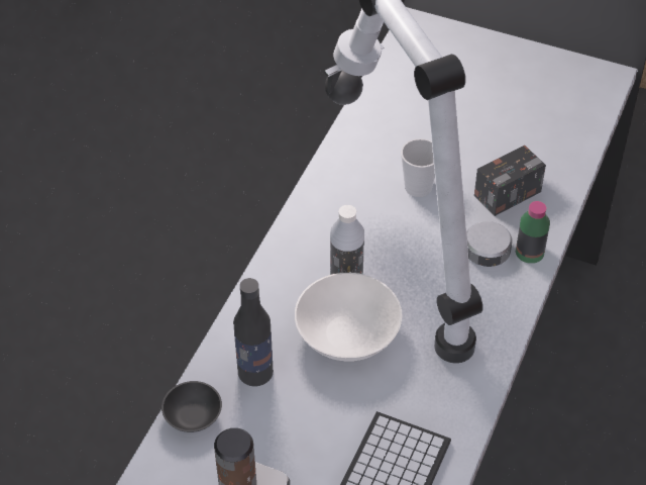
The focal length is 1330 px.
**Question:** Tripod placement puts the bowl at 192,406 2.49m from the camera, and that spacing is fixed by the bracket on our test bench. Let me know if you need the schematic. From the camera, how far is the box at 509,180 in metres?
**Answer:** ~2.76m.

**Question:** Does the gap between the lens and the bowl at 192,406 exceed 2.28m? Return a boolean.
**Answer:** True

